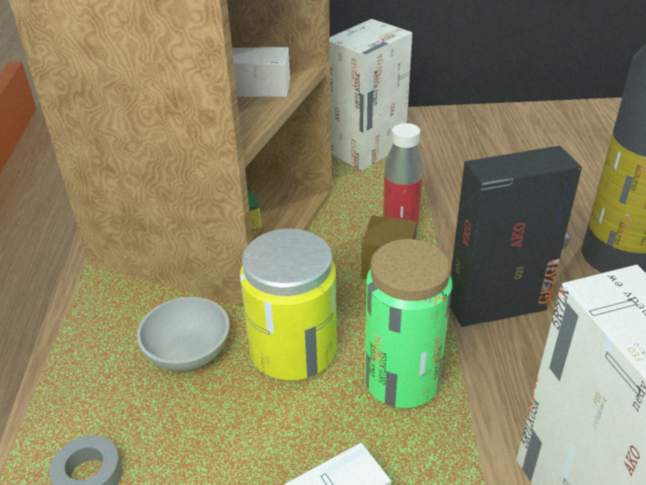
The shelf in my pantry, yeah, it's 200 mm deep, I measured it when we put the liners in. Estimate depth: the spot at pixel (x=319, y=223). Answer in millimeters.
879 mm

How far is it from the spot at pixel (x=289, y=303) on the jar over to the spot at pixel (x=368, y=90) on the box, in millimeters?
387 mm

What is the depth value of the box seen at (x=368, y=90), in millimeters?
901 mm

